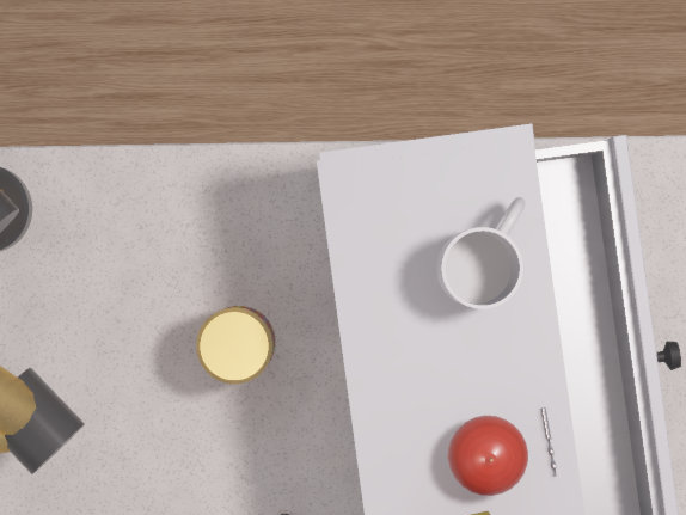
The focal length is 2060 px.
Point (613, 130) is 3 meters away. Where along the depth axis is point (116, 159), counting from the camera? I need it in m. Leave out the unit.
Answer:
2.08
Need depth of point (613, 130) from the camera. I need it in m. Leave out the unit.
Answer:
3
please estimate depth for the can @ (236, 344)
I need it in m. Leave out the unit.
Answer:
1.97
